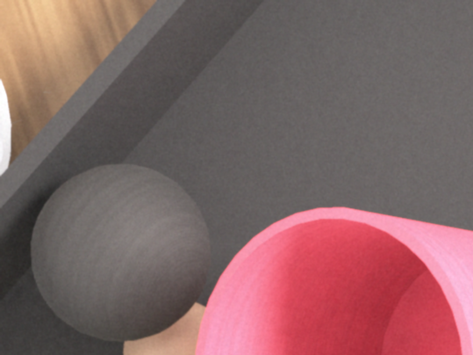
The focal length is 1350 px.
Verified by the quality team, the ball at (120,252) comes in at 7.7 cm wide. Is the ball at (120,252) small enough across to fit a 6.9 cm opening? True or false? False.
